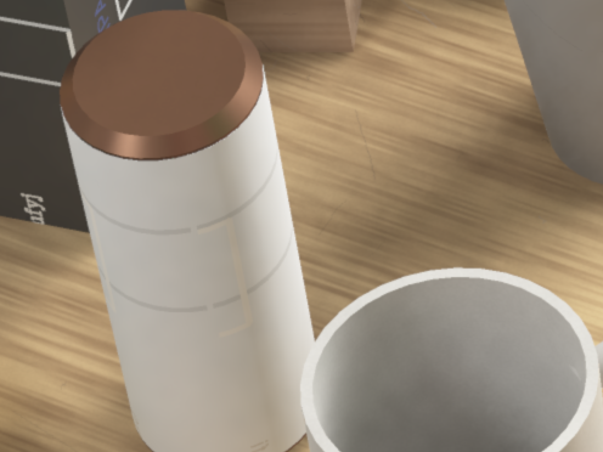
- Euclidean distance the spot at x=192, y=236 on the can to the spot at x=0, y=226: 0.16 m
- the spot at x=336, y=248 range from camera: 1.41 m
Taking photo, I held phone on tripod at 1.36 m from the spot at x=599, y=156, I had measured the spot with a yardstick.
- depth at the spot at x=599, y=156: 1.36 m
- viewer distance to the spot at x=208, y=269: 1.25 m
